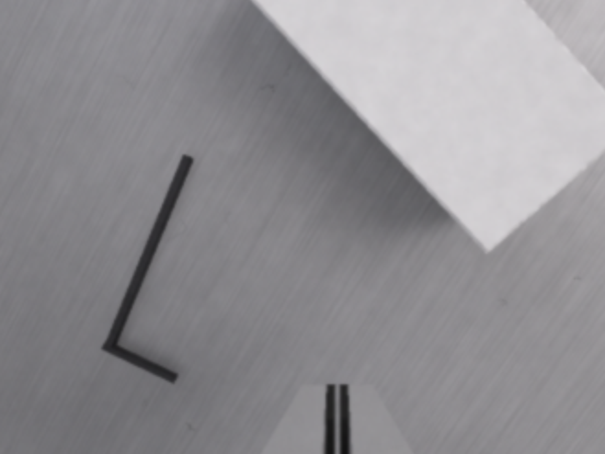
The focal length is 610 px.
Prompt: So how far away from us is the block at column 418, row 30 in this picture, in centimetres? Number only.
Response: 12.1

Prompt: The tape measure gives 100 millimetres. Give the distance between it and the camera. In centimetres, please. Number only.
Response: 10

